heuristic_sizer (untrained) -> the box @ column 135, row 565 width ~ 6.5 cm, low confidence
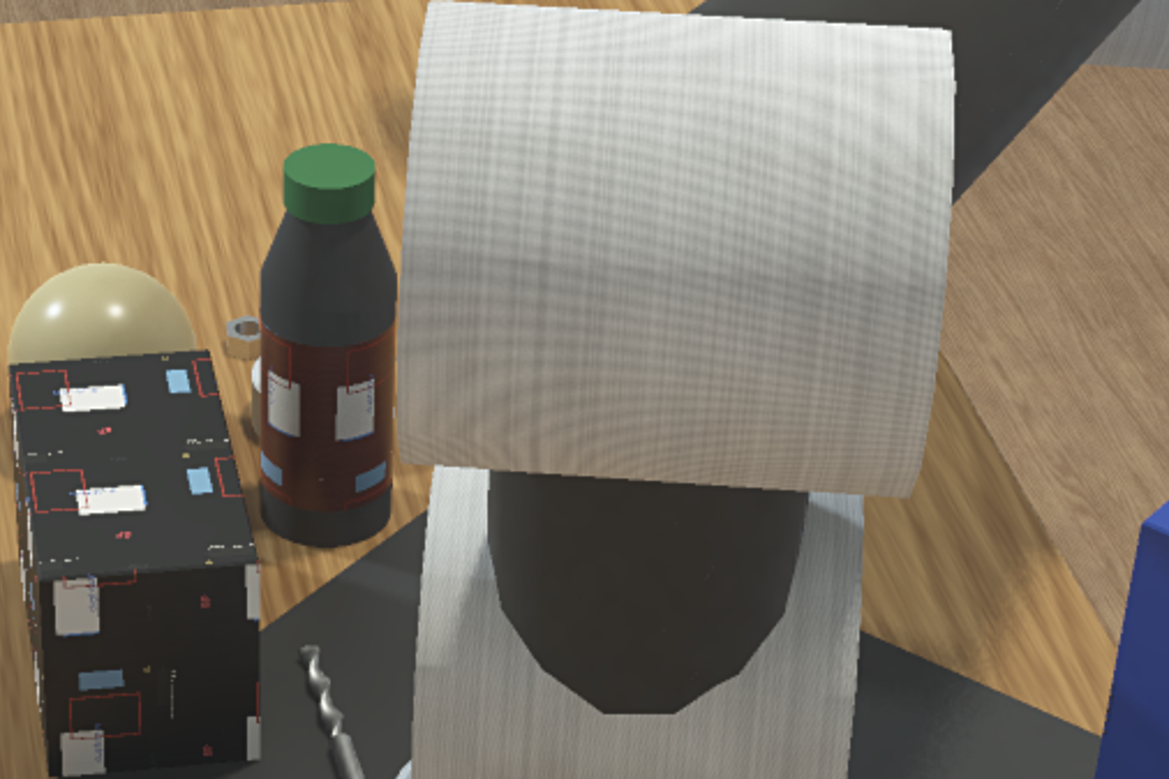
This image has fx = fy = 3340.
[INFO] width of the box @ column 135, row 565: 7 cm
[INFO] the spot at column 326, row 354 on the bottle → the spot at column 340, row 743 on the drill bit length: 13.6 cm
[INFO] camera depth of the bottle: 109.3 cm
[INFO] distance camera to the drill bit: 103.8 cm
